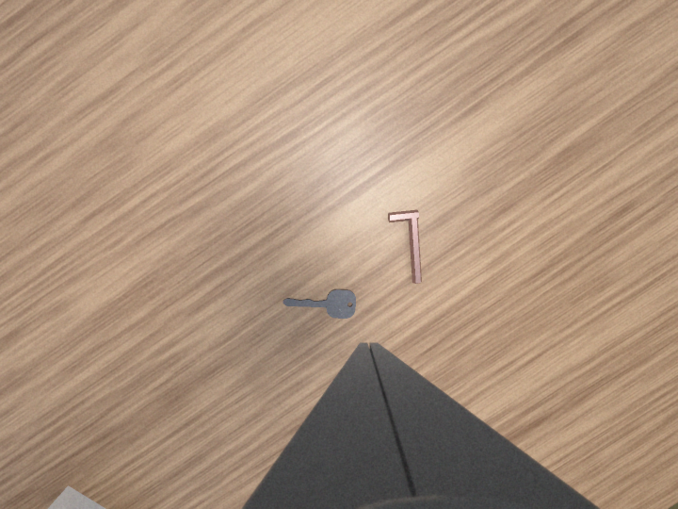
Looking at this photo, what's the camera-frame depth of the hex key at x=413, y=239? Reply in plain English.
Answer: 249 millimetres or so.
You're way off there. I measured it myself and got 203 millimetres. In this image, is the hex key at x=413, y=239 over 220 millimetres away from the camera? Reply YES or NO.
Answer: NO
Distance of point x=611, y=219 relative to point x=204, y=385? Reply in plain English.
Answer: It comes to 286 millimetres.
